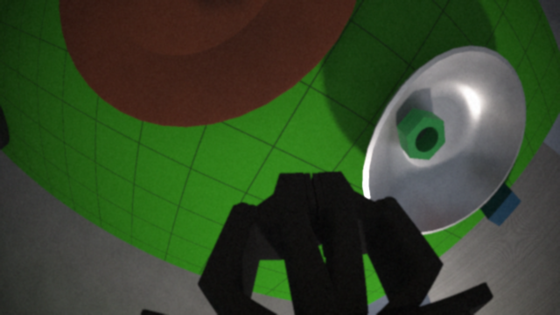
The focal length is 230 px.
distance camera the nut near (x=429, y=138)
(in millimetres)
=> 147 millimeters
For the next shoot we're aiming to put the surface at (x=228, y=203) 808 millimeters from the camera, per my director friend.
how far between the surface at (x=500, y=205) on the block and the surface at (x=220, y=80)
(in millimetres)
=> 288 millimeters
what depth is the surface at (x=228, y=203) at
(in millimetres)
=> 200 millimeters
